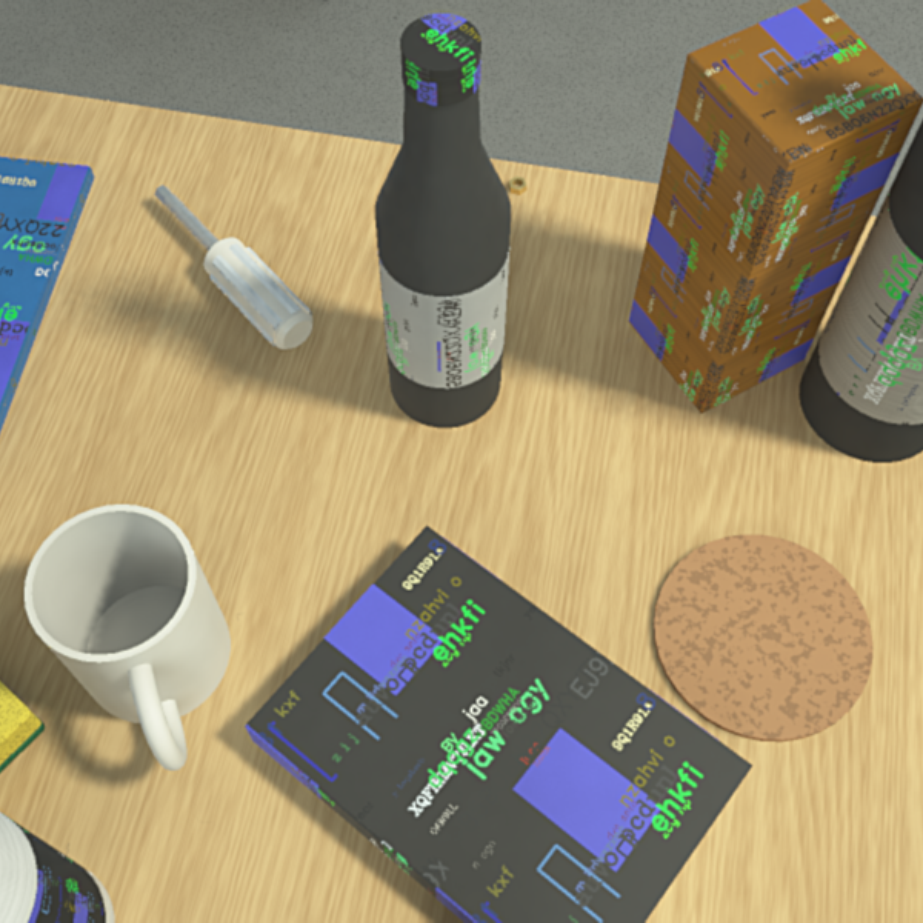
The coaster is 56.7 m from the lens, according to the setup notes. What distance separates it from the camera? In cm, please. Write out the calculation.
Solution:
56.7 m can't be right, so I'll go by the picture.
Actual size ≈ 10.2 cm
Opposite edges: (683, 559), (840, 715)
Size in the image = √((840 − 683)² + (715 − 559)²) = 221 px
Focal length ≈ 1190 px
Distance from the camera = focal length × actual size ÷ size in the image = 1190 × 10.2 ÷ 221 = 54.9 cm
